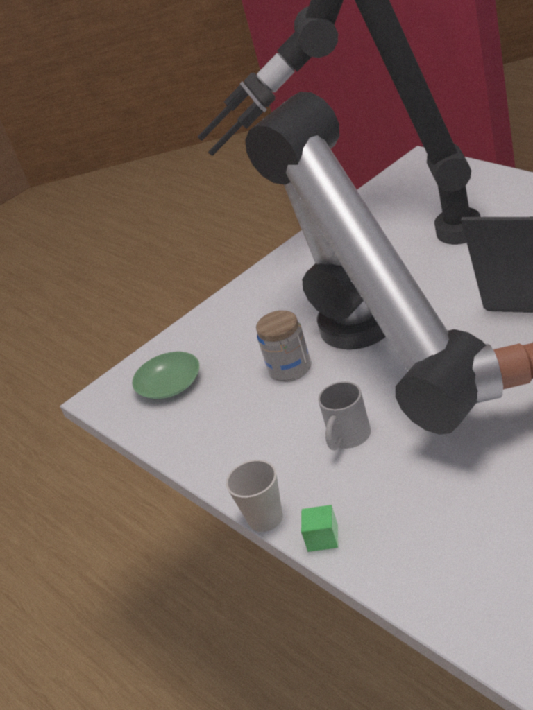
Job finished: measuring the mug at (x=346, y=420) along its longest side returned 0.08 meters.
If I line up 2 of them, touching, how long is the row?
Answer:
0.16 meters.
